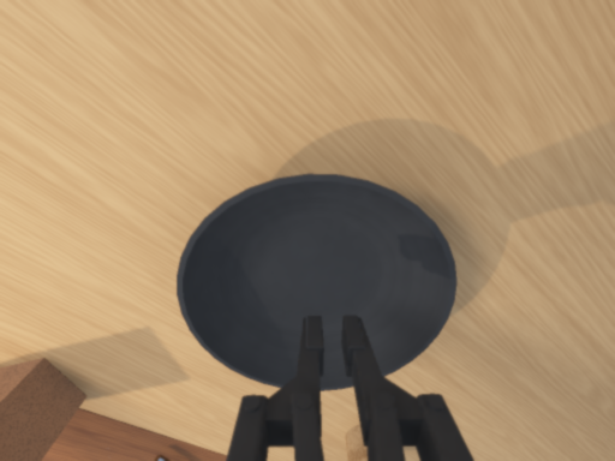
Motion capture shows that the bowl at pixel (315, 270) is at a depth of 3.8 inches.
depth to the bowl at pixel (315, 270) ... 3.8 inches
